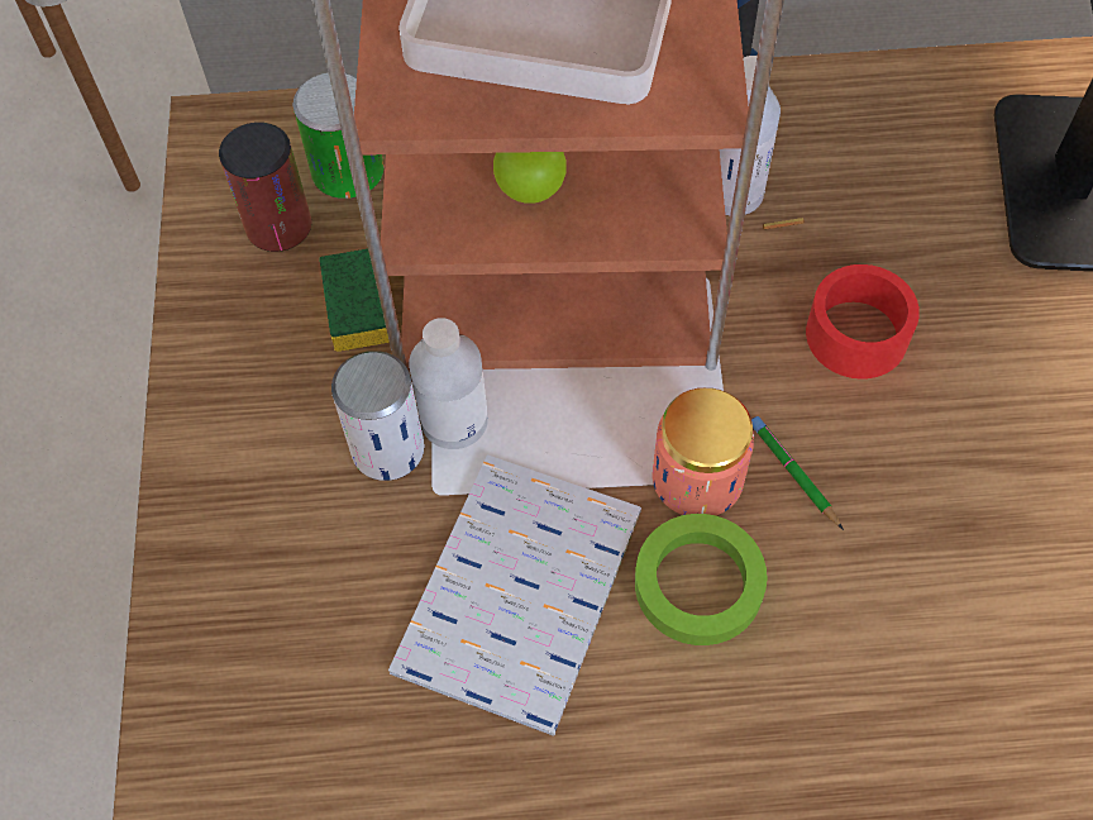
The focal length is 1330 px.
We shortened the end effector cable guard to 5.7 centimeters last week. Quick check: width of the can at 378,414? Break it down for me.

Distance from the camera ≈ 110.7 cm
Opposite edges: (342, 426), (415, 405)
Size in pixels = √((415 - 342)² + (426 - 405)²) = 76 px
Real size = distance from the camera · size in pixels / focal length = 110.7 · 76 / 1330 = 6.3 cm
